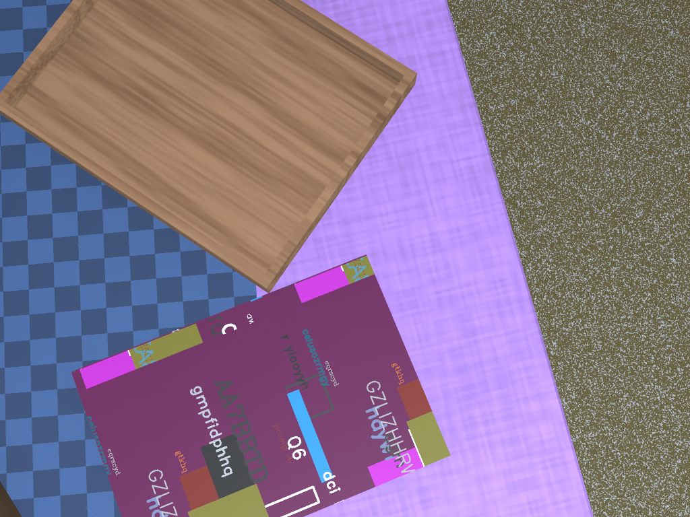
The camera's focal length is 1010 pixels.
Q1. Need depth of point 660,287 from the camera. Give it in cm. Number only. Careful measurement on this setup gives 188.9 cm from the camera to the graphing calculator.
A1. 149.9

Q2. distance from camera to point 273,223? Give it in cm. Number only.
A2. 65.8

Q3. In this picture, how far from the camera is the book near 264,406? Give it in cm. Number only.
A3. 62.8

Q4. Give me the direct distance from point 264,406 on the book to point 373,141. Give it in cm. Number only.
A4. 18.8

